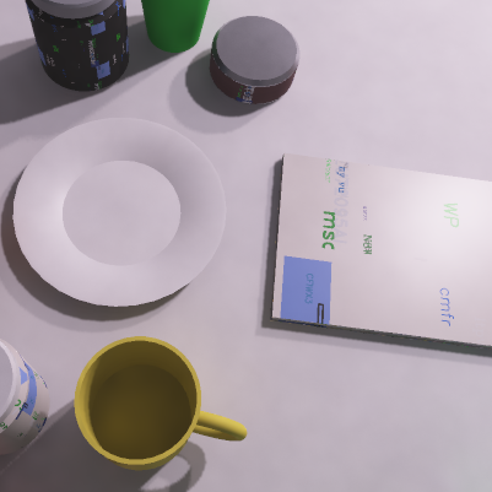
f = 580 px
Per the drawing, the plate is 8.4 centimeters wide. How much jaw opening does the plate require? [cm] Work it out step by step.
True span = 8.4 cm (from the question)
No estimate is needed, so the answer is 8.4 cm.
